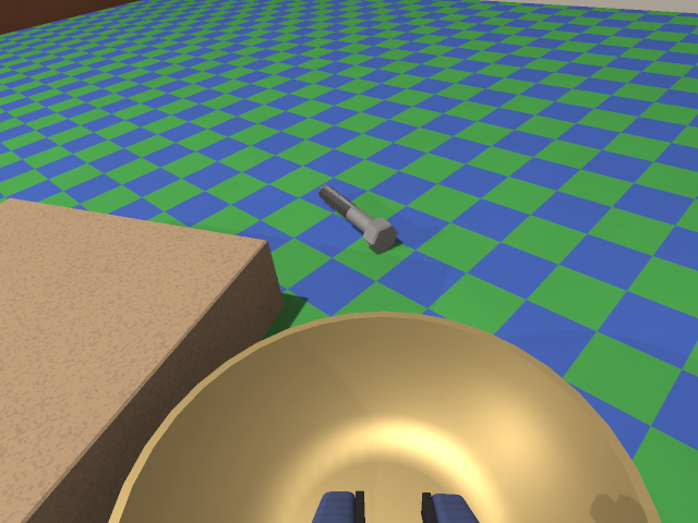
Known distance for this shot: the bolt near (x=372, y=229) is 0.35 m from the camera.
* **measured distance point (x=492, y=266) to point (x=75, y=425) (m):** 0.257
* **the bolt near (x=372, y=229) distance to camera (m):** 0.35
